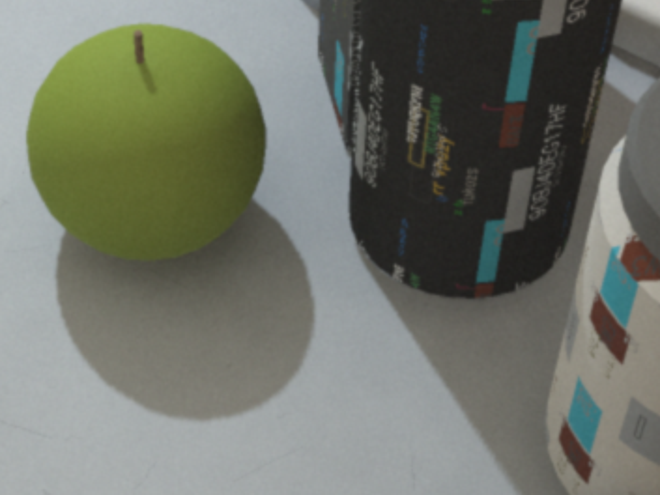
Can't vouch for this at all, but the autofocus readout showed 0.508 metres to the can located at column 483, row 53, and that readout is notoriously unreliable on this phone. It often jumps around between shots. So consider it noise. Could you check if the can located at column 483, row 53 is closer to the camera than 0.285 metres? No
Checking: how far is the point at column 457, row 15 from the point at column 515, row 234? Approximately 0.082 metres
